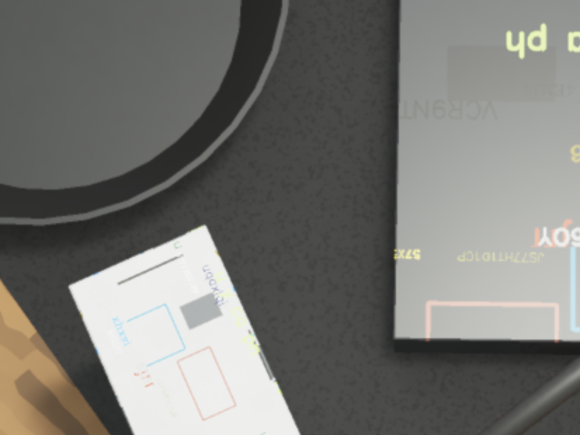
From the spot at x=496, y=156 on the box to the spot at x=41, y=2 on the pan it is 24 cm.
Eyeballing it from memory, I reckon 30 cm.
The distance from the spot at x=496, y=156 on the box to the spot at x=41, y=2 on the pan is 24 cm.
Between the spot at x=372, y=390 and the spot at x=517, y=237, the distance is 10 cm.
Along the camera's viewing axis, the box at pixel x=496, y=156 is 116 cm out.
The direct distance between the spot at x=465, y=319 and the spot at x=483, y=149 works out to 8 cm.
